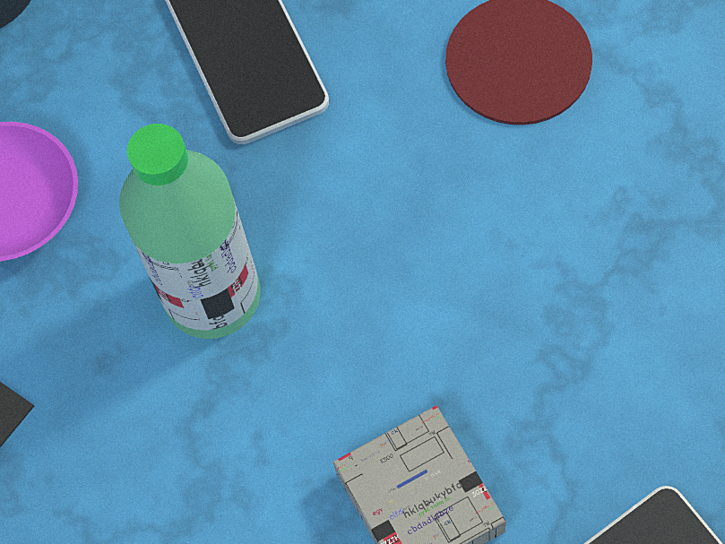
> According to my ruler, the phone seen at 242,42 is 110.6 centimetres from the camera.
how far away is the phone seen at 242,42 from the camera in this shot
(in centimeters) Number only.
110.6
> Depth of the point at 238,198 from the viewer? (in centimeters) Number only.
106.9
